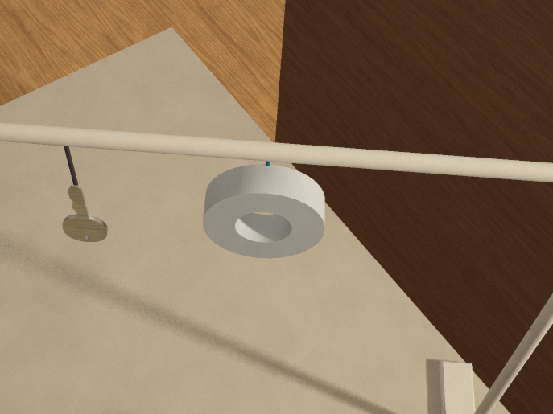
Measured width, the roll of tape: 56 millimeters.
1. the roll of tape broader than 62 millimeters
No
